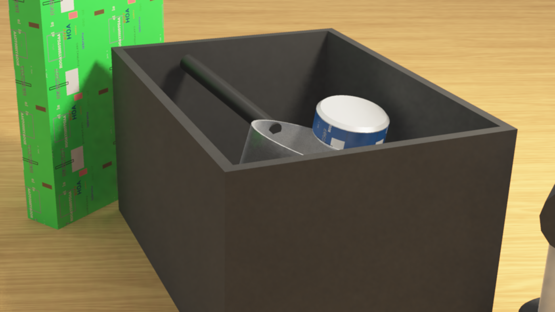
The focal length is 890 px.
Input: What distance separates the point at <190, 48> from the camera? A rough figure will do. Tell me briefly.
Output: Around 111 centimetres.
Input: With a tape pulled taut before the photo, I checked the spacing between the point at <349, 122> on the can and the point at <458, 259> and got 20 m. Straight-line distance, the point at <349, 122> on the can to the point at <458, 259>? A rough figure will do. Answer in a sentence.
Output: I think there's been a mix-up: it looks like 20 centimetres, not 20 m.
